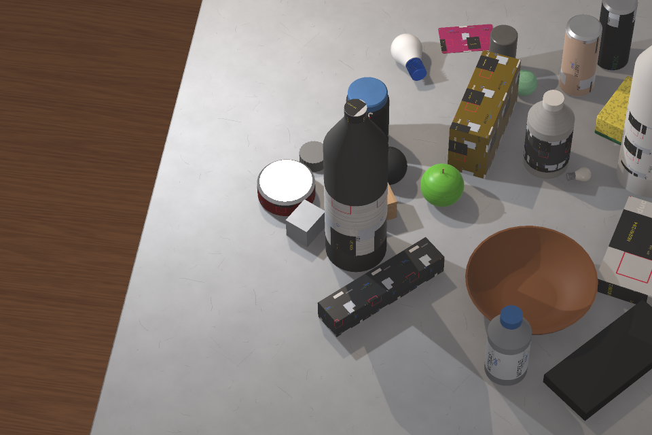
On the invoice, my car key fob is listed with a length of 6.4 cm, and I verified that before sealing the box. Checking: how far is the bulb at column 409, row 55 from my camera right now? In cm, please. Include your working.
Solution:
Real size ≈ 7.0 cm
Endpoints: (396, 38), (426, 70)
Size in pixels = √((426 − 396)² + (70 − 38)²) = 44 px
Focal length ≈ 1900 px
Distance from the camera = focal length × real size / size in pixels = 1900 × 7.0 / 44 = 302.3 cm
